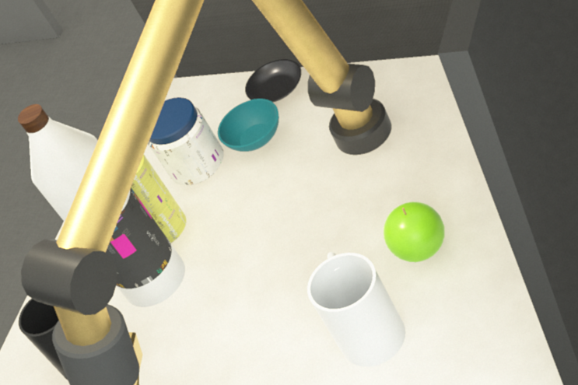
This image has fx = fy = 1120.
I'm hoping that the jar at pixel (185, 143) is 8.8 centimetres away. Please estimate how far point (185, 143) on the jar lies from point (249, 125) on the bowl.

12.4 centimetres

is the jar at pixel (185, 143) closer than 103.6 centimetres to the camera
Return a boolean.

False

